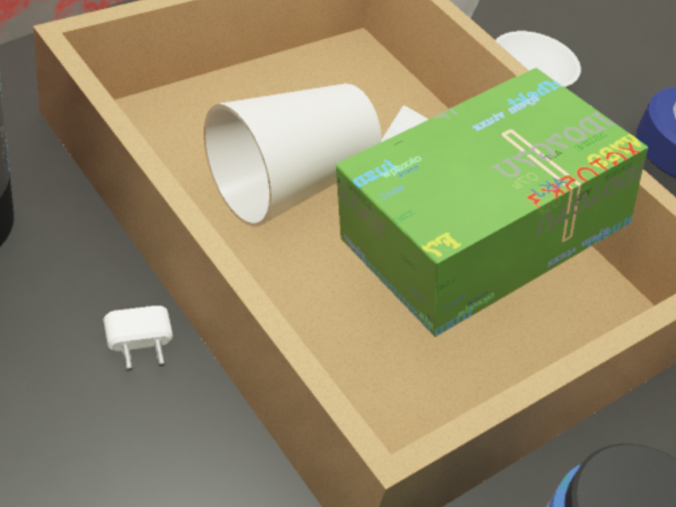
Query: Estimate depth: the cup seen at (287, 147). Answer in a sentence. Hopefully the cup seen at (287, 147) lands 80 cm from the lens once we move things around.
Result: In camera coordinates, the cup seen at (287, 147) has a depth of 64 cm.
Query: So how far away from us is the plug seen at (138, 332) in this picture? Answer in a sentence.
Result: The camera sees the plug seen at (138, 332) at a depth of 60 cm.
